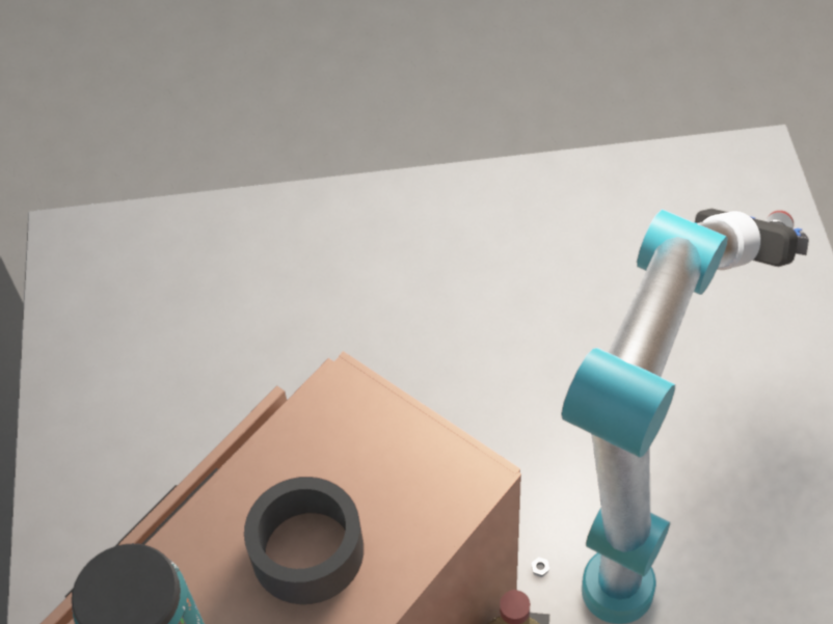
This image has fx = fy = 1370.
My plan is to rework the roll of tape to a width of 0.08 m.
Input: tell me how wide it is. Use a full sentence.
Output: Width-wise, the roll of tape comes in at 0.1 m.
